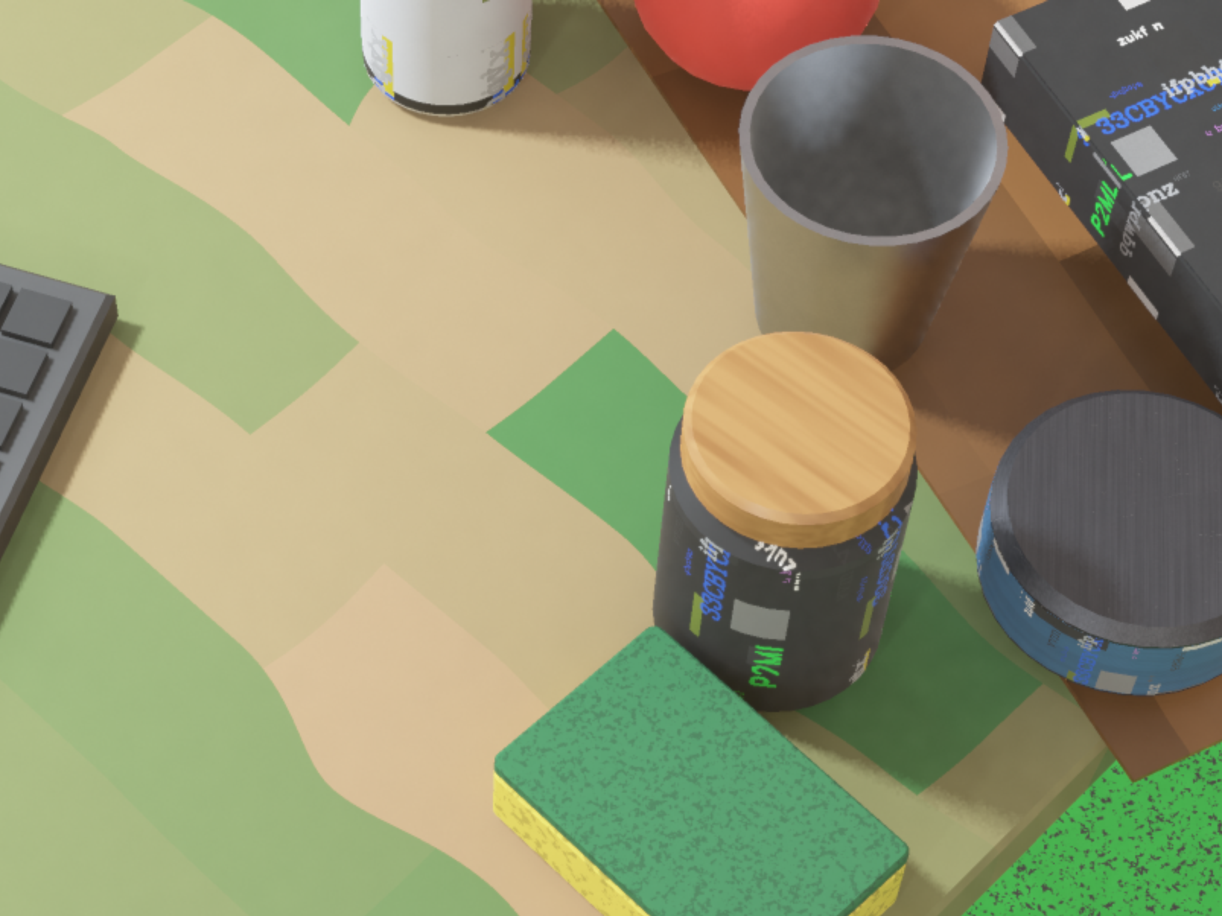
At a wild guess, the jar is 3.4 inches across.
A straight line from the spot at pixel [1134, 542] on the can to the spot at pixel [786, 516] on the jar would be 4.9 inches long.
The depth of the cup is 36 inches.
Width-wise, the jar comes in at 2.5 inches.
